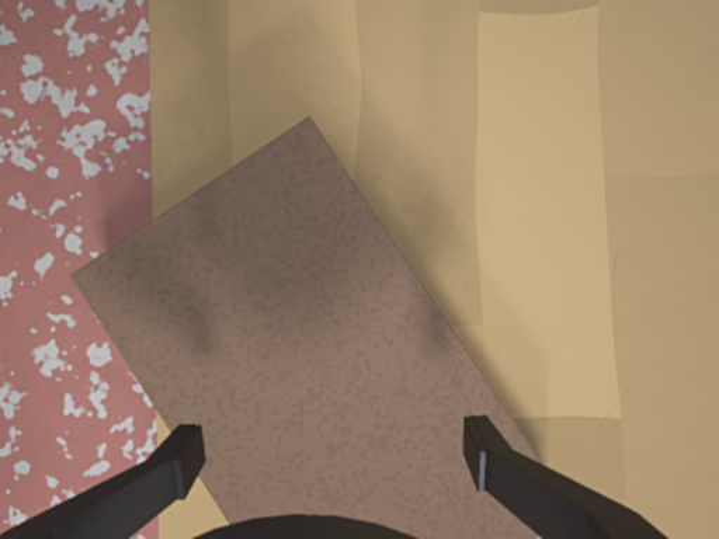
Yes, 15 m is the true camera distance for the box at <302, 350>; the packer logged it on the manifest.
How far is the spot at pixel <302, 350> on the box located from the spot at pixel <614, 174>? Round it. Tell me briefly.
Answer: Close to 16 cm.
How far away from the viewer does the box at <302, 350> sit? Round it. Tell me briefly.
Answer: I think there's been a mix-up: it looks like 15 cm, not 15 m.
